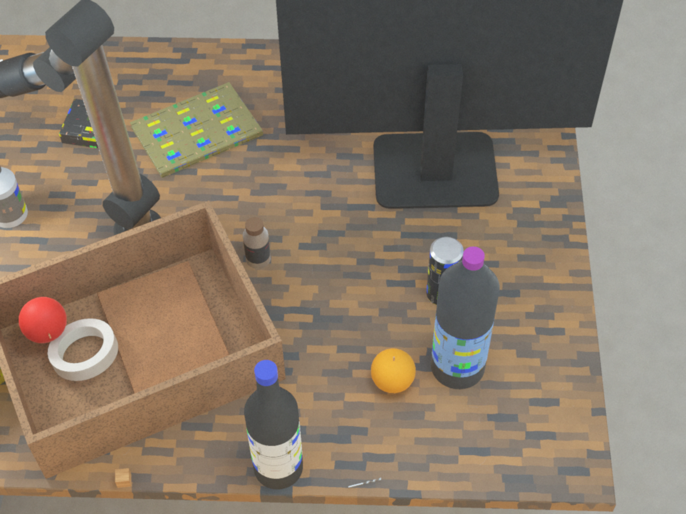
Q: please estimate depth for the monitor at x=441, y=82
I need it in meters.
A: The depth of the monitor at x=441, y=82 is 1.87 m.
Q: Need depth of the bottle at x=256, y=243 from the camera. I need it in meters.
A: The depth of the bottle at x=256, y=243 is 1.93 m.
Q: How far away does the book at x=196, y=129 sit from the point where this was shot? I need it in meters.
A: The z-distance from the camera to the book at x=196, y=129 is 2.15 m.
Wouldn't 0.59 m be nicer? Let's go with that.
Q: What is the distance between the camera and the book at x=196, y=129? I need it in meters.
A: The camera is separated from the book at x=196, y=129 by 2.15 m.
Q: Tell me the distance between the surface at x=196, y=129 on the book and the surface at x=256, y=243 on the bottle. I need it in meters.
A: Measured point to point, the surface at x=196, y=129 on the book and the surface at x=256, y=243 on the bottle are 0.34 m apart.
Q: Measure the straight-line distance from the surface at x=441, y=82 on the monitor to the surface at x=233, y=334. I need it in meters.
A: The vector from the surface at x=441, y=82 on the monitor to the surface at x=233, y=334 has a length of 0.53 m.
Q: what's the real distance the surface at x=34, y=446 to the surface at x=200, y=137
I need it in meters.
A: Going straight from the surface at x=34, y=446 to the surface at x=200, y=137 covers 0.7 m.
